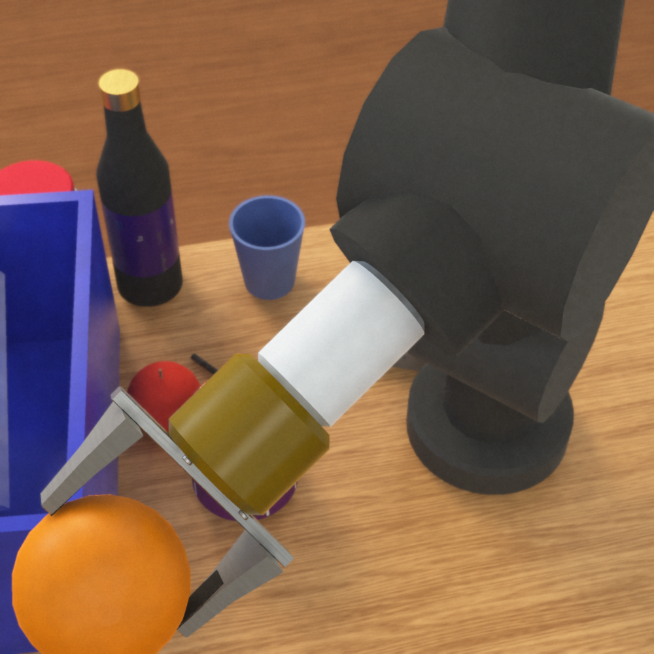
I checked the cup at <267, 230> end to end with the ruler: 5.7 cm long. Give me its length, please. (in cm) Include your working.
True size ≈ 5.7 cm (from the question)
Answer: 5.7 cm
